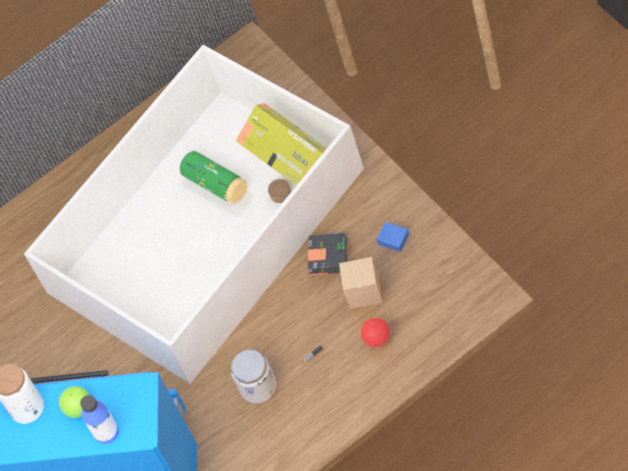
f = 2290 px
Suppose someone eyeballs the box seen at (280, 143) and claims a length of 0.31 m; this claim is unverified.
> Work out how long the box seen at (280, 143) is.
0.17 m
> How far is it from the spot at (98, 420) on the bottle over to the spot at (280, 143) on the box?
0.82 m
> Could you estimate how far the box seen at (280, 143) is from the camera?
4.73 m
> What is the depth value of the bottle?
4.2 m
